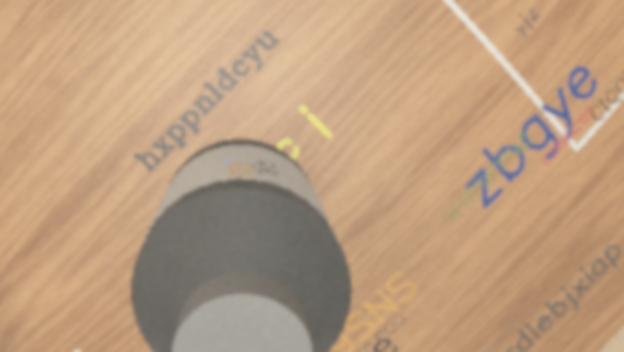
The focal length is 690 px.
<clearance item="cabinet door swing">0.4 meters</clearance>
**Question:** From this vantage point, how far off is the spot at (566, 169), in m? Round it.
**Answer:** Around 0.27 meters

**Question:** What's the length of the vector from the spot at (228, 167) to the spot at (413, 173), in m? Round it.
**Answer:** Around 0.09 meters

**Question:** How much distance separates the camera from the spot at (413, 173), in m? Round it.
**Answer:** Around 0.26 meters

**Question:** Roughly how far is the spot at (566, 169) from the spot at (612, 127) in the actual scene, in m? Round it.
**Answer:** Around 0.03 meters

